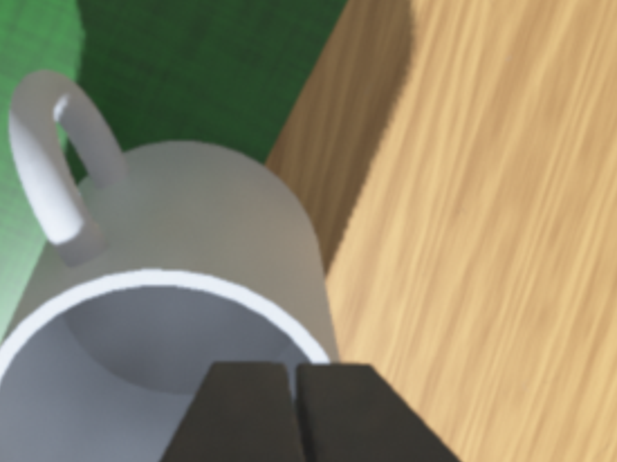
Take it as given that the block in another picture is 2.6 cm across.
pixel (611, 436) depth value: 34 cm
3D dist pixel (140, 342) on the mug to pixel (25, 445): 6.7 cm
